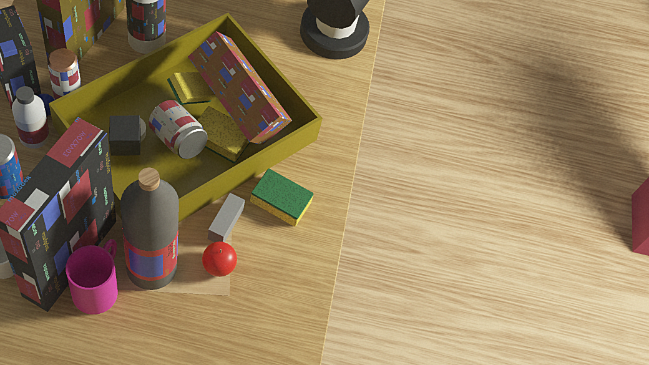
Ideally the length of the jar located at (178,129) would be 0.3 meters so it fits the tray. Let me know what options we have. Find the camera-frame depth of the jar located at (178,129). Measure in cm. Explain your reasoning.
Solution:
Real span: about 11.3 cm
Edges: (156, 107), (200, 151)
Span in pixels = sqrt((200 - 156)^2 + (151 - 107)^2) = 62 px
Focal length: about 880 px
Distance from the camera = focal length * real span / span in pixels = 880 * 11.3 / 62 = 160.4 cm
